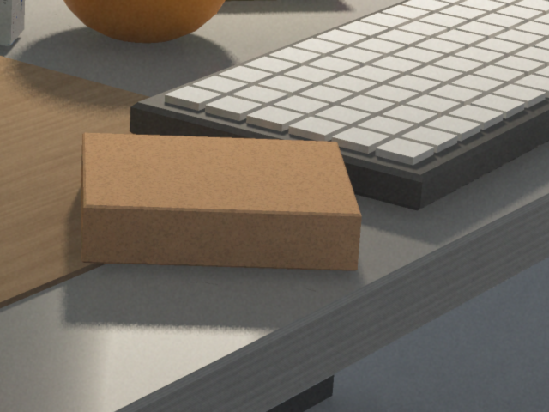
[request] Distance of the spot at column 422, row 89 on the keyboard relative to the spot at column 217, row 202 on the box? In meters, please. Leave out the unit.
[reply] 0.179
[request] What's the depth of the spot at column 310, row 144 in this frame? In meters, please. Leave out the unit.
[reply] 0.88
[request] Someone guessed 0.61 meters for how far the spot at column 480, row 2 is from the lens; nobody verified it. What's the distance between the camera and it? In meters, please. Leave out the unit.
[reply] 1.105
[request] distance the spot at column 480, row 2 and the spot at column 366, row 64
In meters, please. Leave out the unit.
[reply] 0.123
